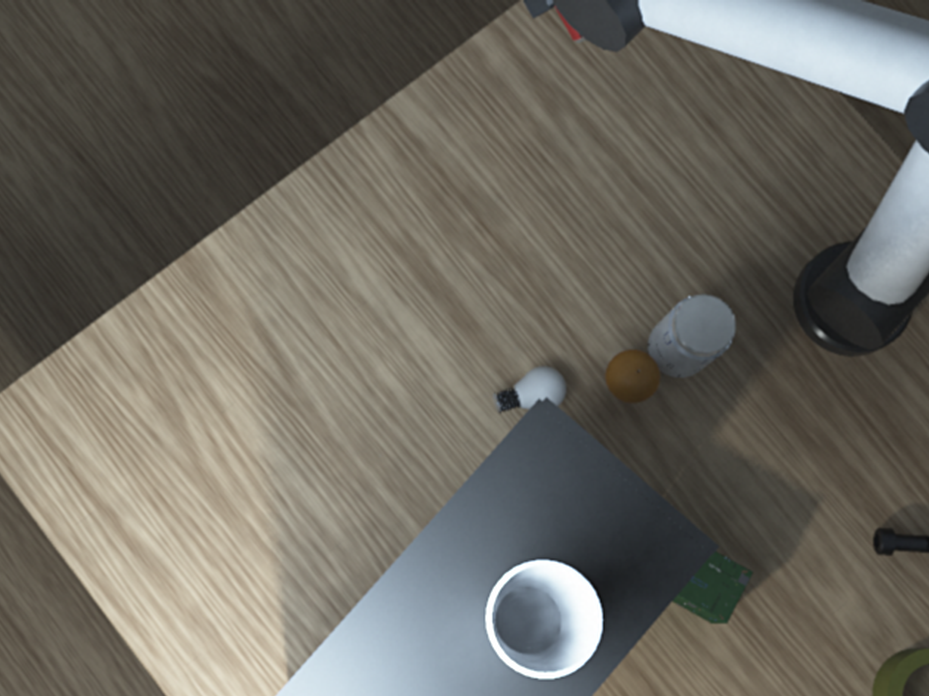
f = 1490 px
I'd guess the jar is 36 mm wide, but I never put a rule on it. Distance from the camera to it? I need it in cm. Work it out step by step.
Actual size ≈ 6.9 cm
Edge pixels: (669, 312), (714, 358)
Size in pixels = √((714 - 669)² + (358 - 312)²) = 64 px
Depth = focal length × actual size / size in pixels = 1490 × 6.9 / 64 = 160.6 cm
